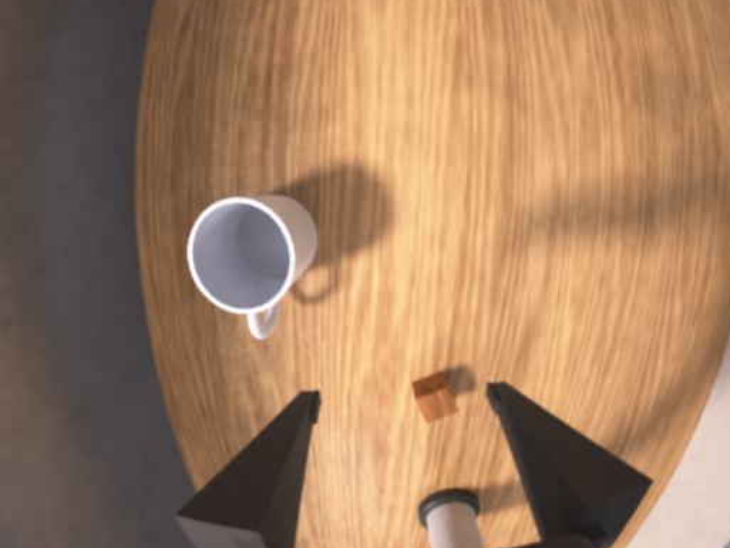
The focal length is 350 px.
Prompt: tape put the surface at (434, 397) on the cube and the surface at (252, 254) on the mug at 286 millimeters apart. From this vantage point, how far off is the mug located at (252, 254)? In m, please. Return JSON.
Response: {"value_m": 0.421}

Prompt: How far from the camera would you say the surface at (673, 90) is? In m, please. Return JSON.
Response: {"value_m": 0.342}

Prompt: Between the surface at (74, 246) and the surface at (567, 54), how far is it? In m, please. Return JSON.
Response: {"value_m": 0.836}

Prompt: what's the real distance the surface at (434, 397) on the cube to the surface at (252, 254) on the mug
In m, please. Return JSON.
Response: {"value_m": 0.286}

